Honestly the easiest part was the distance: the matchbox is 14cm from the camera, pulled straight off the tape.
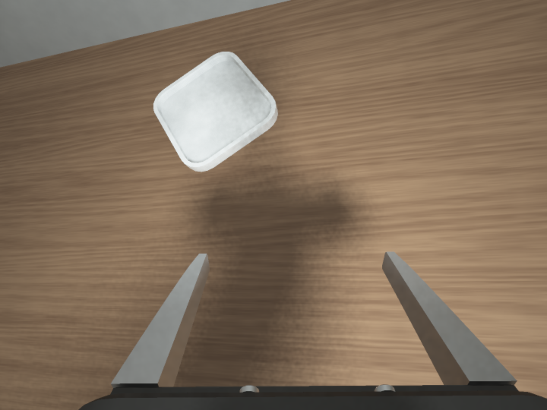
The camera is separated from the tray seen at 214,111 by 39.2cm.
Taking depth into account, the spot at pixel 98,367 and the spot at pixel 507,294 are 44.9cm apart.
